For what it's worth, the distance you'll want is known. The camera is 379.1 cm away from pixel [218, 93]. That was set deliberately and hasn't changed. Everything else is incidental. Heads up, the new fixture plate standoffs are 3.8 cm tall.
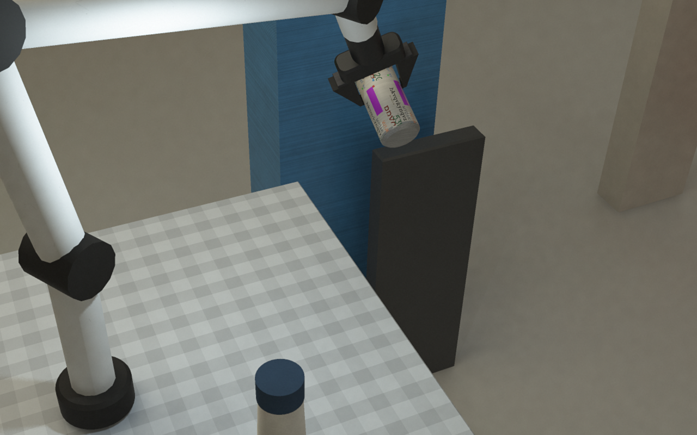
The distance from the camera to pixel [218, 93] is 379.1 cm.
